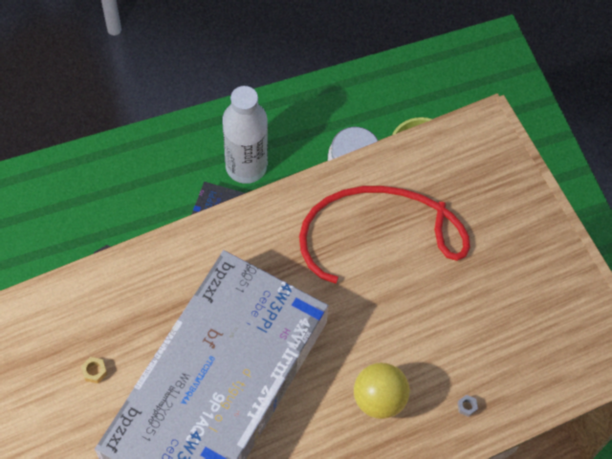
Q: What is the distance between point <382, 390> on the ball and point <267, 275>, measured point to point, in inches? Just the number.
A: 4.7
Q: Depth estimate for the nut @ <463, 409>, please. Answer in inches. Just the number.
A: 35.3
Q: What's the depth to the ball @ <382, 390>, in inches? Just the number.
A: 34.2
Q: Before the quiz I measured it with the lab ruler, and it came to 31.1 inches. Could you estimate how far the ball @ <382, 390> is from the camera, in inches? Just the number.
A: 31.1
